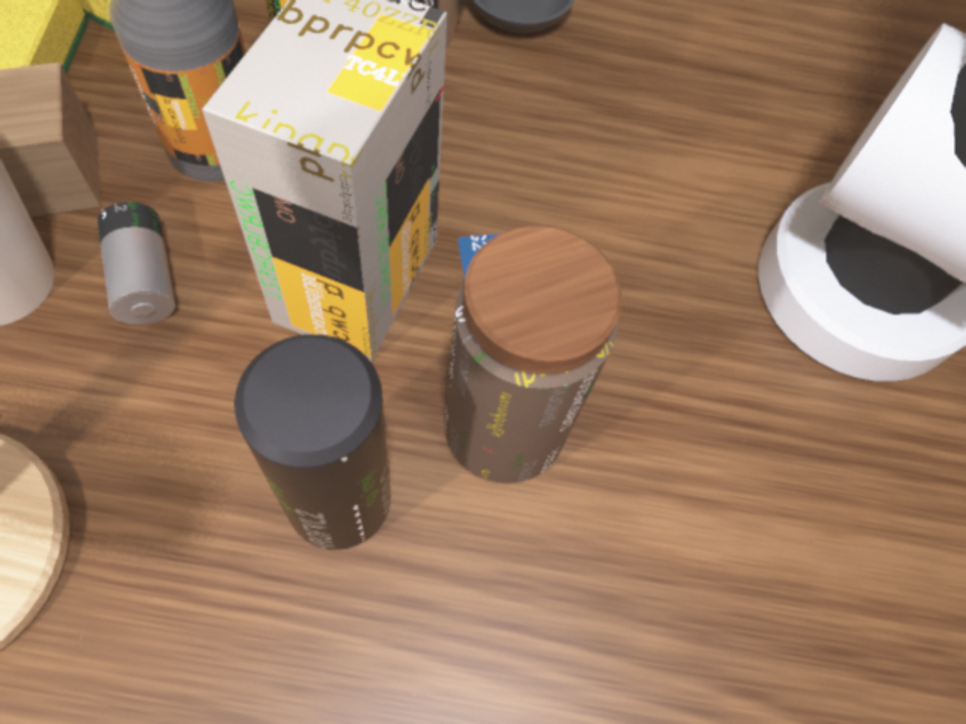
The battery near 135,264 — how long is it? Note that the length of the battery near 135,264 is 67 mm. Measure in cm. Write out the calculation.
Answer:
Real span = 6.7 cm, as given
Answer: 6.7 cm
